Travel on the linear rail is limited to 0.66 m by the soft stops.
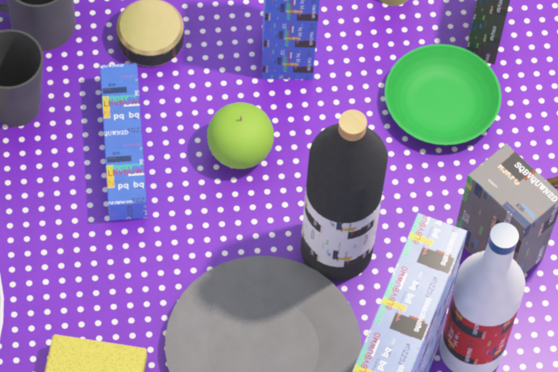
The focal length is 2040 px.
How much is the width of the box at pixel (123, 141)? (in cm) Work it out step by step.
Distance from the camera ≈ 250.2 cm
Edge pixels: (104, 142), (141, 140)
Apparent size = √((141 − 104)² + (142 − 140)²) = 37 px
Real size = distance from the camera × apparent size ÷ focal length = 250.2 × 37 ÷ 2040 = 4.5 cm
